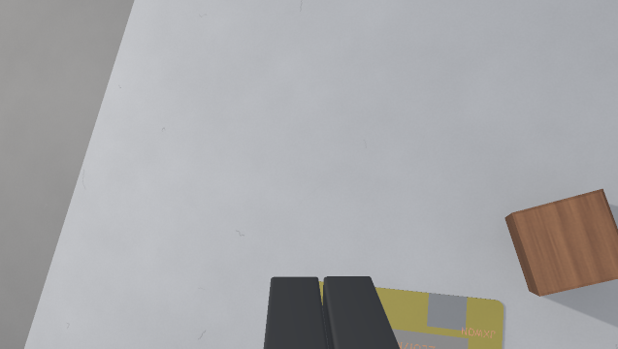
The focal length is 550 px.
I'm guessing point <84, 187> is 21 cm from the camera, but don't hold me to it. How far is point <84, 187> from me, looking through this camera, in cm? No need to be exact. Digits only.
29

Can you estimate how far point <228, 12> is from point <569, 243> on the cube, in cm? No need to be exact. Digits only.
19

